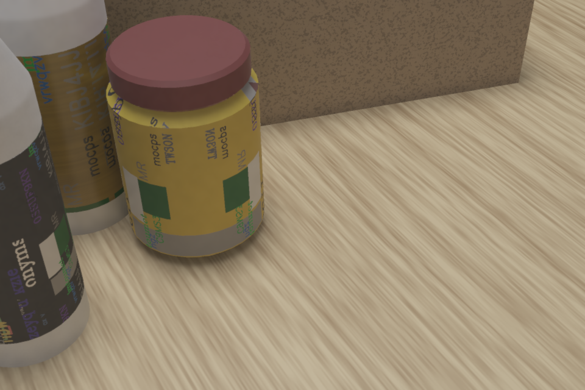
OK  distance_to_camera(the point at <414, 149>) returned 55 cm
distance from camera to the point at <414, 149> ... 55 cm
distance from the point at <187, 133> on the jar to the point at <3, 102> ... 10.2 cm
